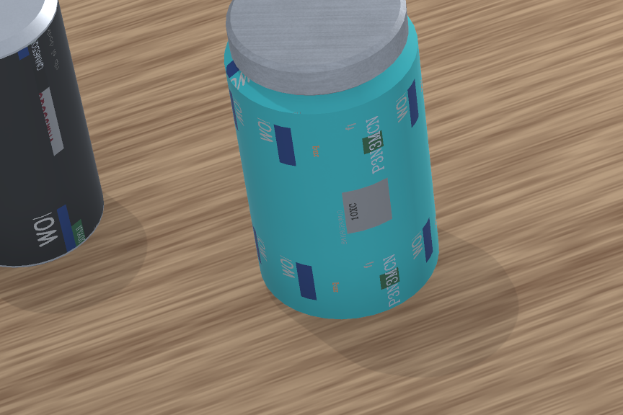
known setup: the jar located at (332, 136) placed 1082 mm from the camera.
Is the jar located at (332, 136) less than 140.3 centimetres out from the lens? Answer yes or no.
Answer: Yes.
